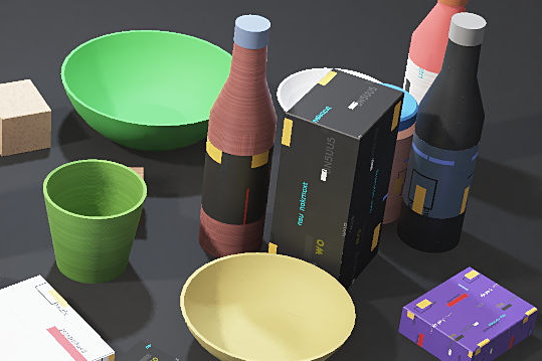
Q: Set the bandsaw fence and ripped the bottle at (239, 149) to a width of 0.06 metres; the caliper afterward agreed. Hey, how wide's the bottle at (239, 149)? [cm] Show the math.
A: Real span = 6.0 cm, as given
Answer: 6.0 cm
